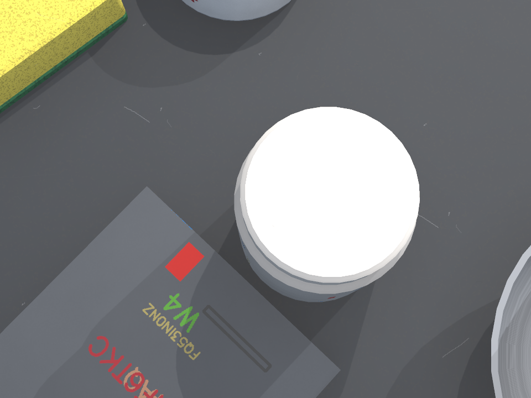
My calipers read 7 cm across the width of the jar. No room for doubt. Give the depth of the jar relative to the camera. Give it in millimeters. 262
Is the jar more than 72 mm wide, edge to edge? No
